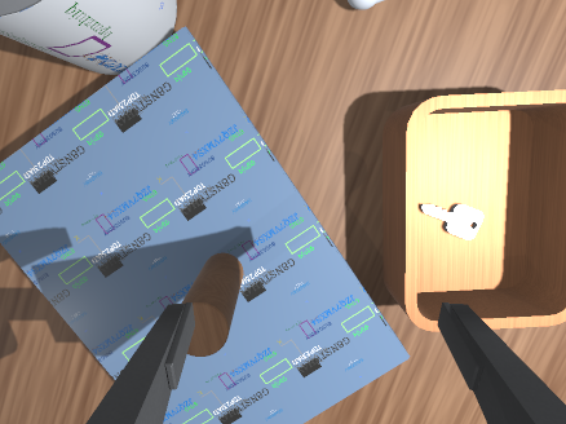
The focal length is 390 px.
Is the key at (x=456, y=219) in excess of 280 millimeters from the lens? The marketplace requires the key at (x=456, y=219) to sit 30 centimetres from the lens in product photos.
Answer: No
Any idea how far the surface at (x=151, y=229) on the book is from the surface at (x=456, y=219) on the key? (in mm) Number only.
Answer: 179
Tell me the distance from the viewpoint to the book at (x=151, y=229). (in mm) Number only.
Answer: 219
